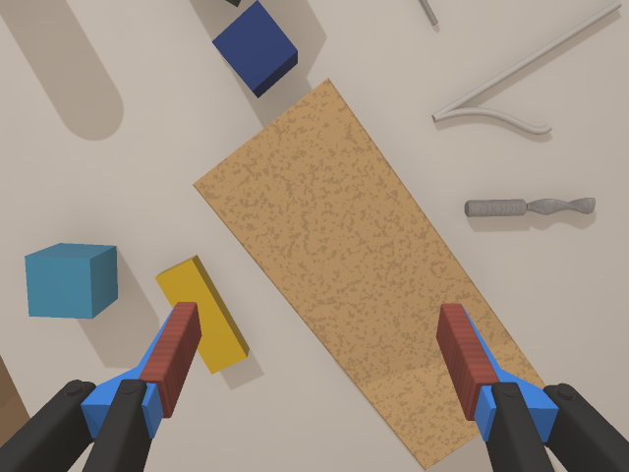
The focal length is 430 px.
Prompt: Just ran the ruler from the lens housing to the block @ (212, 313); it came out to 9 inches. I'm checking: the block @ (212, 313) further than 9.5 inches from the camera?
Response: no

